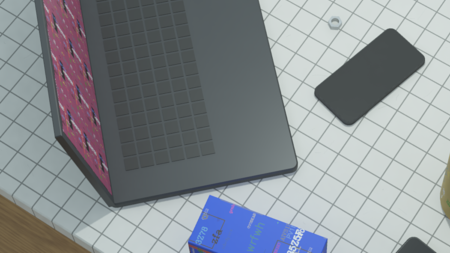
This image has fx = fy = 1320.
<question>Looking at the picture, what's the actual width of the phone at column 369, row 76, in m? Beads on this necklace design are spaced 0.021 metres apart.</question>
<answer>0.07 metres</answer>
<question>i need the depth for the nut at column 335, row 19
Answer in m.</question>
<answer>1.73 metres</answer>
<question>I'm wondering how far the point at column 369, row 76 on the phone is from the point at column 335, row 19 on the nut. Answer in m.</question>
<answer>0.1 metres</answer>
